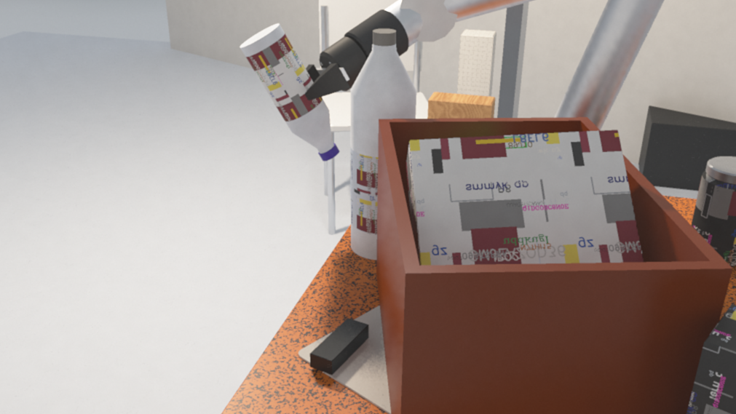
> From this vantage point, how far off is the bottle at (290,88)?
The camera is 1078mm from the bottle at (290,88).
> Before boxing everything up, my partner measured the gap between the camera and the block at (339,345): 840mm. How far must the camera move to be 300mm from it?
That would be 540mm.
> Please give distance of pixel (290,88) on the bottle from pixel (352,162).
Straight line: 147mm.
